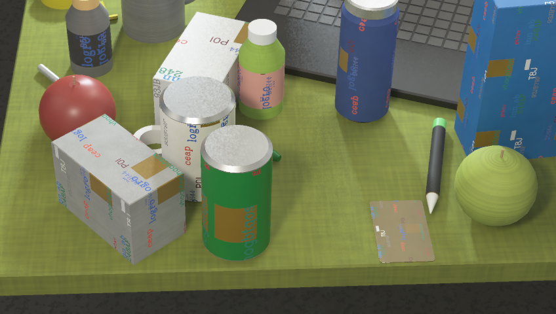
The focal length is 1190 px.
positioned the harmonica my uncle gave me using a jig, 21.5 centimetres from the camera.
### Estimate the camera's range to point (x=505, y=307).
approximately 212.2 centimetres

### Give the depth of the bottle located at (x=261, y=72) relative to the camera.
approximately 125.6 centimetres

